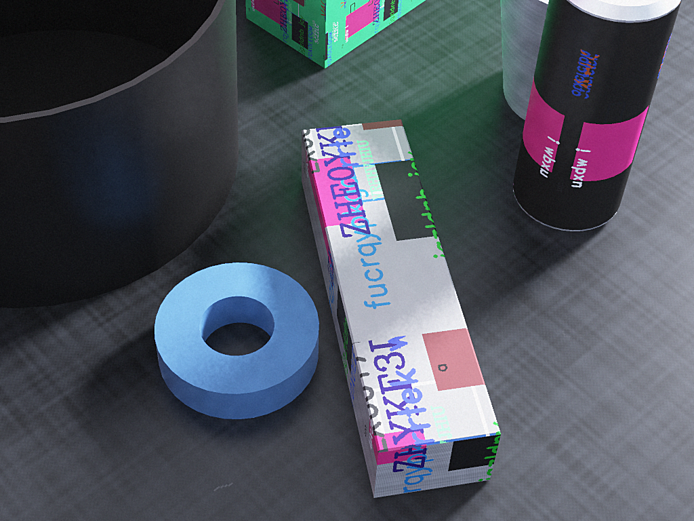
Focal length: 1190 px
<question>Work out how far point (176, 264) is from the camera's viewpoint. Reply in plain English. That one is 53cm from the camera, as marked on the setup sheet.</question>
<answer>Relative to the camera, point (176, 264) sits at a depth of 53cm.</answer>
